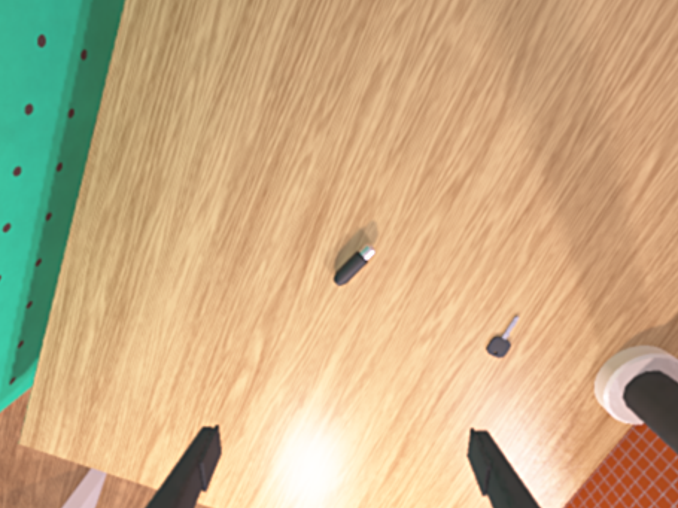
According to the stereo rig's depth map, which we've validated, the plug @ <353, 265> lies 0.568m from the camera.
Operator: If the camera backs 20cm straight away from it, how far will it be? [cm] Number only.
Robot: 76.8
